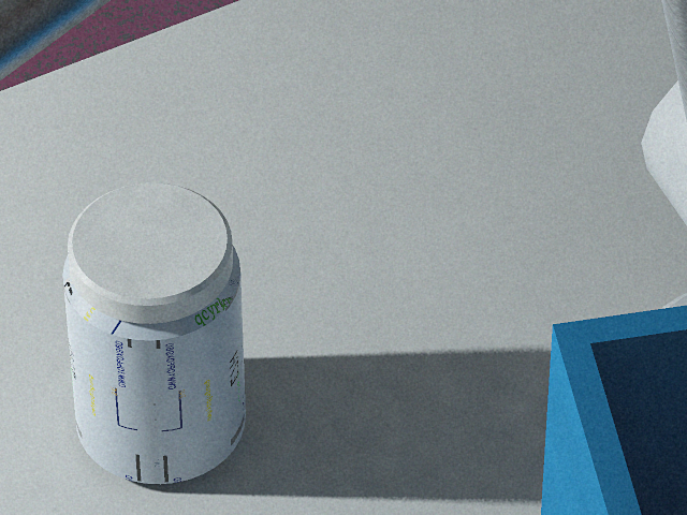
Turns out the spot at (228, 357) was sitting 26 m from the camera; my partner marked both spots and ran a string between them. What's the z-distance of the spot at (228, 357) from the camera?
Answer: About 1.51 m, going by the photo. Is 26 m a typo?
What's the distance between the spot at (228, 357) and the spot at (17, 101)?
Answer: approx. 0.24 m
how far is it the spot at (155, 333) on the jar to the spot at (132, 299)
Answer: approx. 0.02 m
